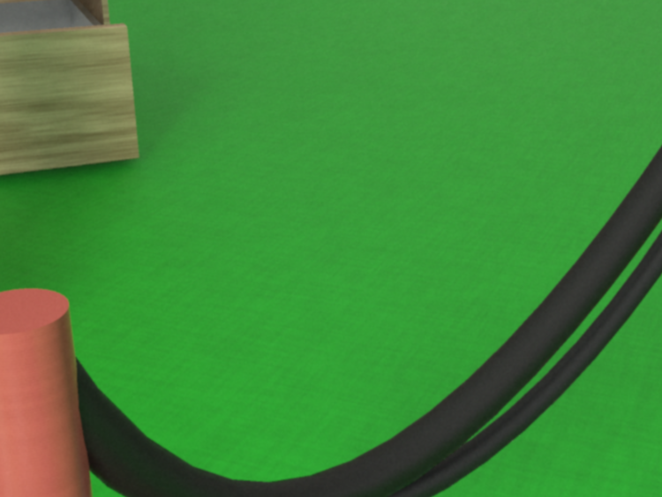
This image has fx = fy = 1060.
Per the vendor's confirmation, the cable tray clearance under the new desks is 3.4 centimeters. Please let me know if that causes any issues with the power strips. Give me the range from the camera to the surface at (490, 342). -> 63.2 centimeters.
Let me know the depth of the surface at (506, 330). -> 64.6 centimeters.
